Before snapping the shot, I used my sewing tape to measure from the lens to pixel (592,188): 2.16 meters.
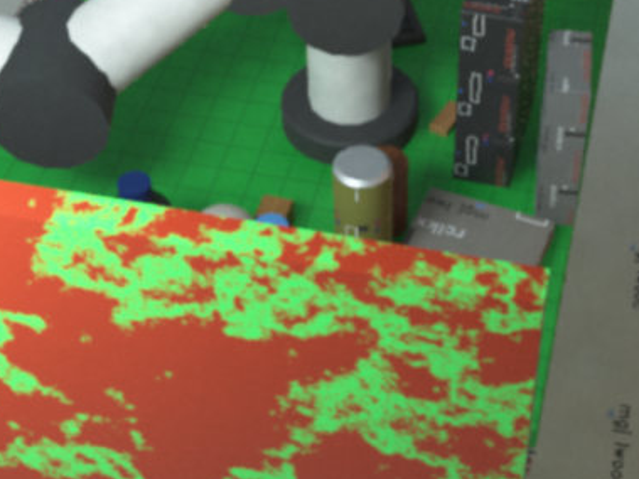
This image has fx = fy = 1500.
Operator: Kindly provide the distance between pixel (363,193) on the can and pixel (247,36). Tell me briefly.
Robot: Straight line: 0.33 meters.
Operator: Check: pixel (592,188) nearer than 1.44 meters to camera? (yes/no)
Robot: No.
